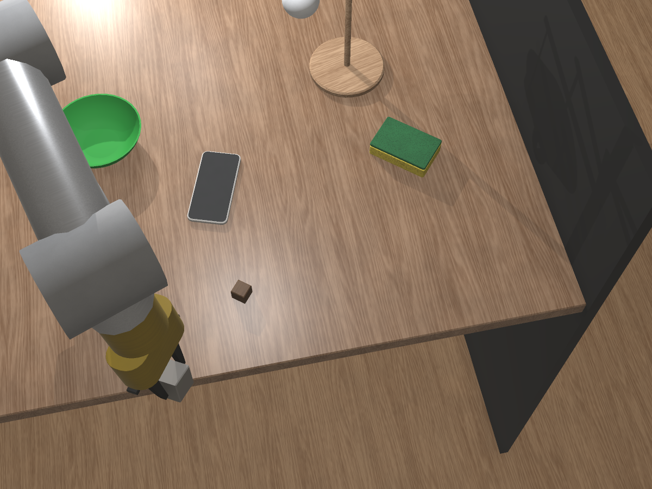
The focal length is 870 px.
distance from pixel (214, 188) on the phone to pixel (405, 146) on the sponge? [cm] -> about 34.3 cm
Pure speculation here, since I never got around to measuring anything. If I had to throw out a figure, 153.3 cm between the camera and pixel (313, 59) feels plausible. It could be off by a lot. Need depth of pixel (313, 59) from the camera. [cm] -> about 164.4 cm
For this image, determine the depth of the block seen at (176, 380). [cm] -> about 107.9 cm
